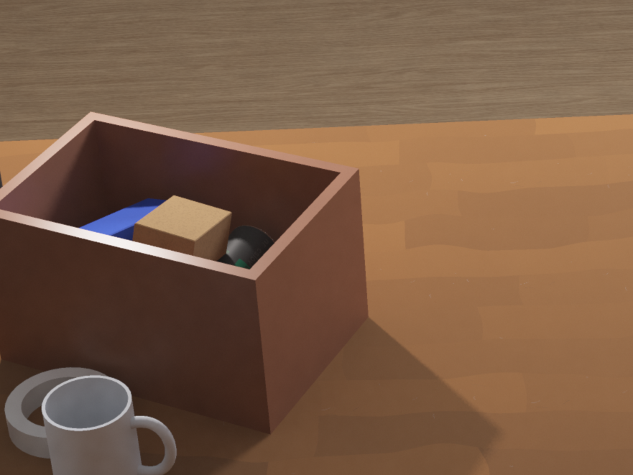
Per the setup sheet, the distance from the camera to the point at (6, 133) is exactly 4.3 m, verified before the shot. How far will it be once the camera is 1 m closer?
3.3 m
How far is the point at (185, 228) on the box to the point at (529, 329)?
around 0.36 m
